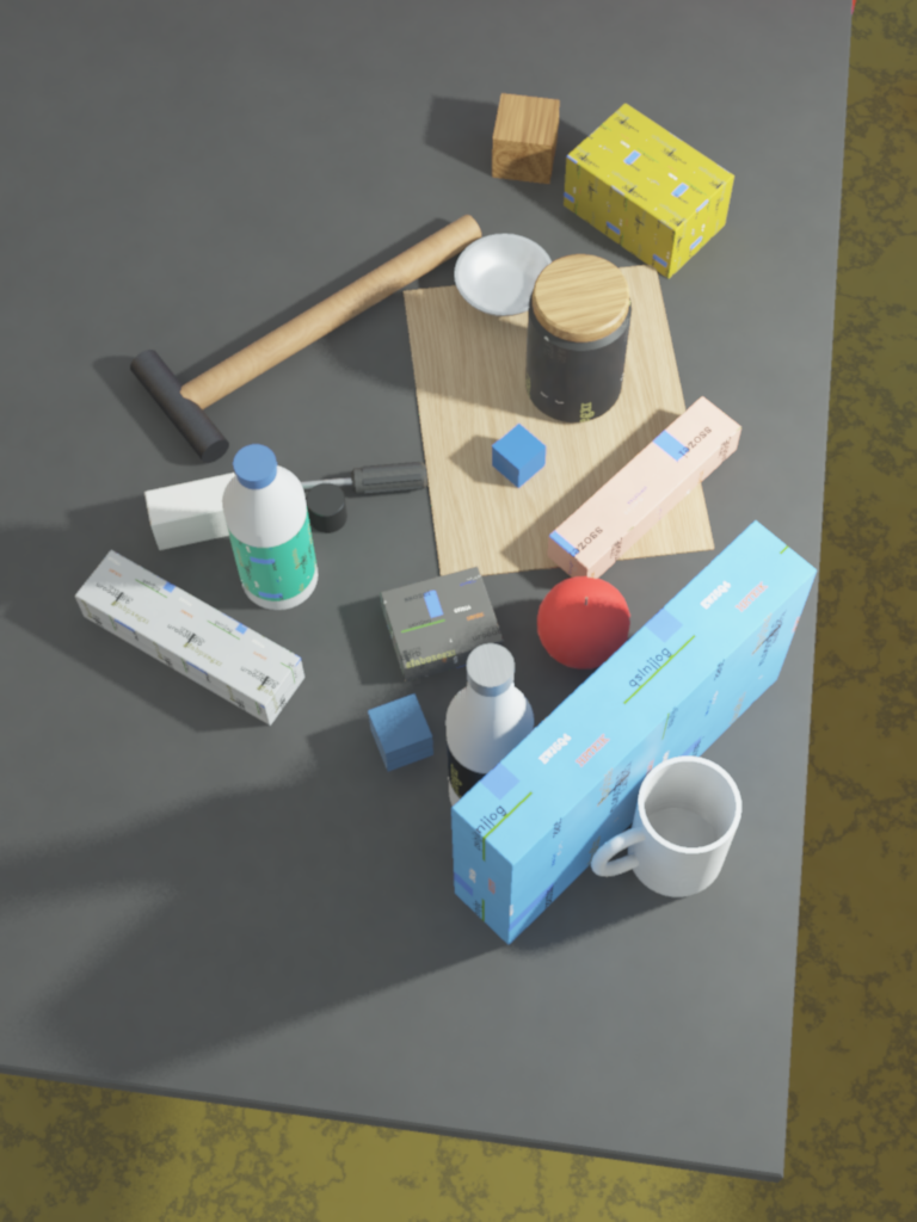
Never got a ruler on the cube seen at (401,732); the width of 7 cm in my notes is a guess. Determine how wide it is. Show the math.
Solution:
Distance ≈ 134.8 cm
Edges: (376, 741), (426, 723)
Size in pixels = √((426 − 376)² + (741 − 723)²) = 53 px
Focal length ≈ 1810 px
Real size = distance × size in pixels ÷ focal length = 134.8 × 53 ÷ 1810 = 3.9 cm
